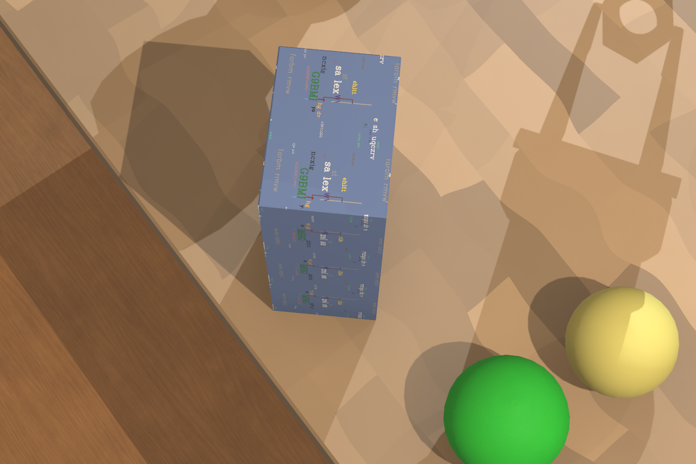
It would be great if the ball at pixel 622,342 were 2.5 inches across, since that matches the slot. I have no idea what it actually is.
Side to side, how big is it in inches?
around 2.6 inches
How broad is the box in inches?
around 2.5 inches
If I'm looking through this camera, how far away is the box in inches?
around 25.4 inches
